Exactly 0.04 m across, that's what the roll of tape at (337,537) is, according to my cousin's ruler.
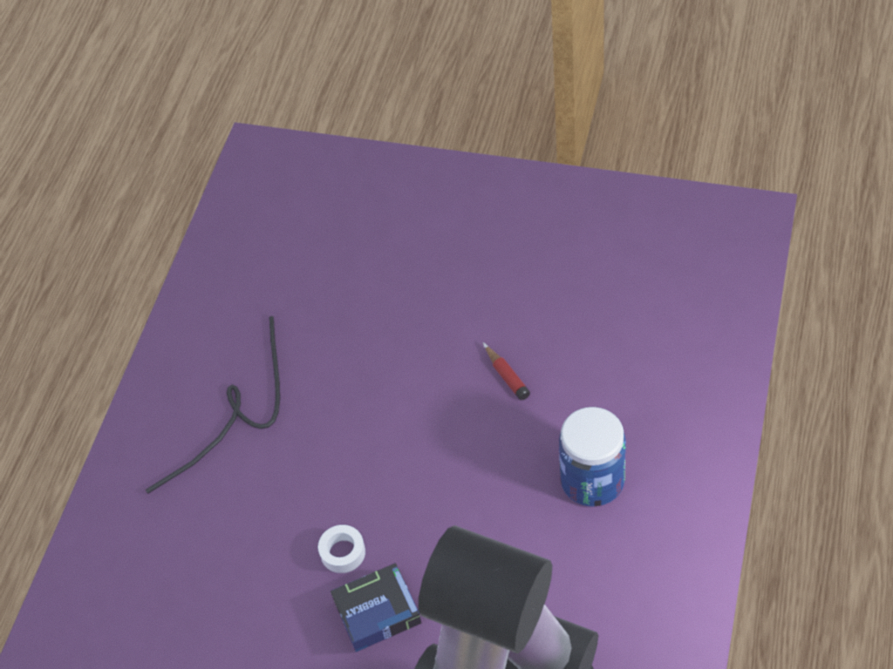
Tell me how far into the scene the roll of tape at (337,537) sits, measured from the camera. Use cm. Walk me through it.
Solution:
Actual span ≈ 4.0 cm (your figure)
Opposite edges: (321, 555), (362, 542)
Span in pixels = sqrt((362 - 321)^2 + (555 - 542)^2) = 43 px
Focal length ≈ 1490 px
Depth = focal length * actual span / span in pixels = 1490 * 4.0 / 43 = 138.6 cm
